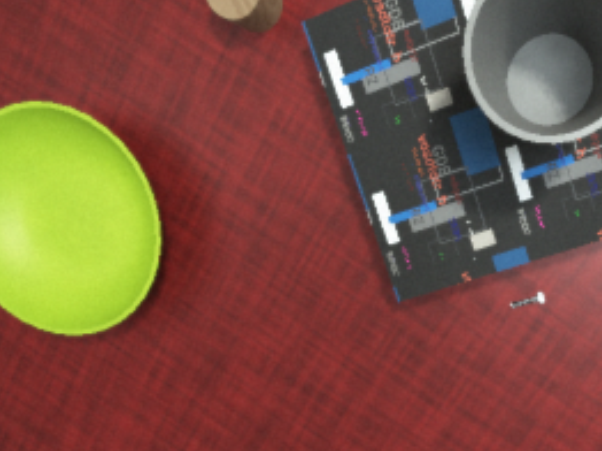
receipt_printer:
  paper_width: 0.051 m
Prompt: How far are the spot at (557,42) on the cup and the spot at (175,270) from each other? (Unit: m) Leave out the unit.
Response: 0.283

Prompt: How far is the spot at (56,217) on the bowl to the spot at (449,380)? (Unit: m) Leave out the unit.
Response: 0.289

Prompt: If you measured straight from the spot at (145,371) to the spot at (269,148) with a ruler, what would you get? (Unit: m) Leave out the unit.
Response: 0.185

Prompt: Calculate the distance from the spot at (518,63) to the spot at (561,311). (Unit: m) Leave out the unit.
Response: 0.148

